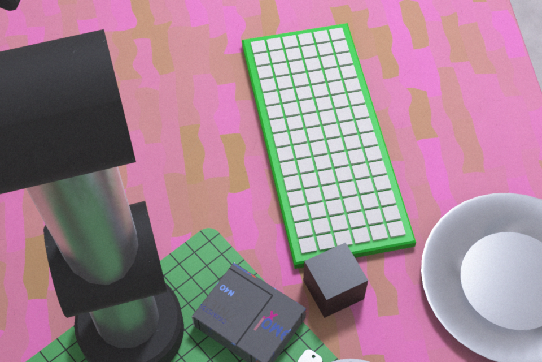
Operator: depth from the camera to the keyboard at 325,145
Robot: The depth is 1026 mm.
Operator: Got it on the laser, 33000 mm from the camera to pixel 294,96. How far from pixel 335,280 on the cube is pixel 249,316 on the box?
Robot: I'd say 91 mm.
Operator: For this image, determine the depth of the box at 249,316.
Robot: It's about 912 mm away.
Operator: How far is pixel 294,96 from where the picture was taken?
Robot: Roughly 1059 mm. The 33000 mm figure must have the wrong number or unit.
